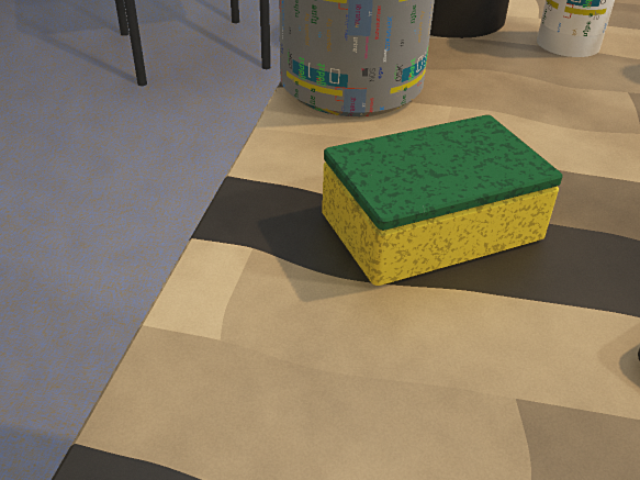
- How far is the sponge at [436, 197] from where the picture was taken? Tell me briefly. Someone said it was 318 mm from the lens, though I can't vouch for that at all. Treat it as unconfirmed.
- Depth: 277 mm.
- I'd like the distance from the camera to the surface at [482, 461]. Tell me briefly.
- That's 225 mm.
